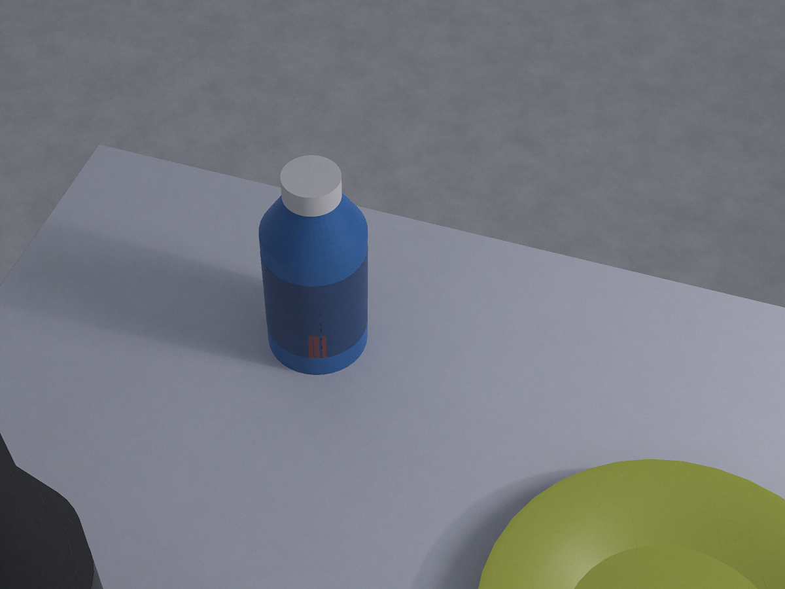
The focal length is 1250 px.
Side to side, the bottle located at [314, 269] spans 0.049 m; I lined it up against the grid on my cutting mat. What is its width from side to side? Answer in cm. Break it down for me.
Actual size = 4.9 cm (your figure)
So the width is 4.9 cm.
